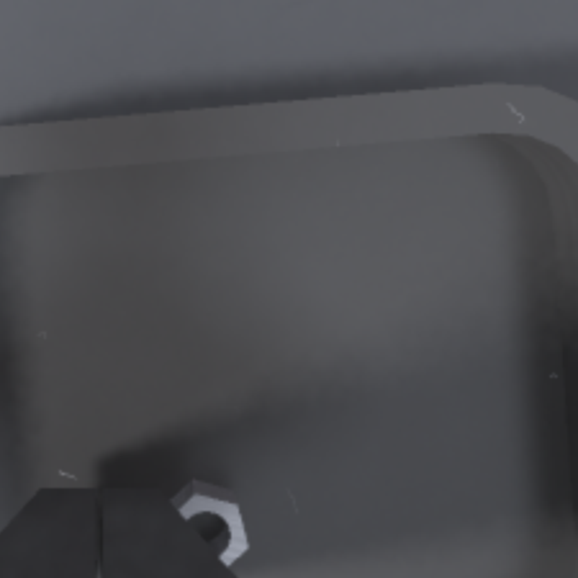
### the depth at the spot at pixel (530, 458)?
It's roughly 134 millimeters from the lens.

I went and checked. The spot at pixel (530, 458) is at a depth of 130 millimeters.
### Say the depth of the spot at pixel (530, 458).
It's 130 millimeters away.

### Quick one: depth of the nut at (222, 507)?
119 millimeters.

